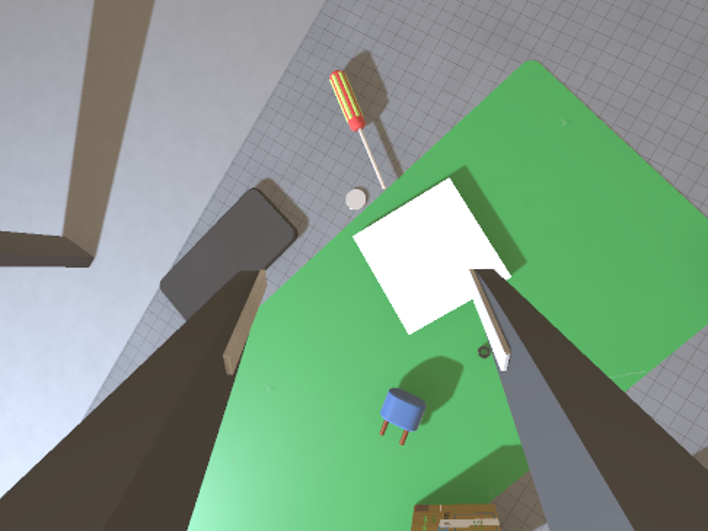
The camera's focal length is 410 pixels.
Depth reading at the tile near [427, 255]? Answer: 36.5 centimetres
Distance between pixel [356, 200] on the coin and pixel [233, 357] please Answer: 29.2 centimetres
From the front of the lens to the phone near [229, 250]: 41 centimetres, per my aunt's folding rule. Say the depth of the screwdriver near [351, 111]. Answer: 37.5 centimetres
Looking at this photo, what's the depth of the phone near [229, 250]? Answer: 41 centimetres
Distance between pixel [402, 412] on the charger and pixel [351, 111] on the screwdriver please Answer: 27.3 centimetres
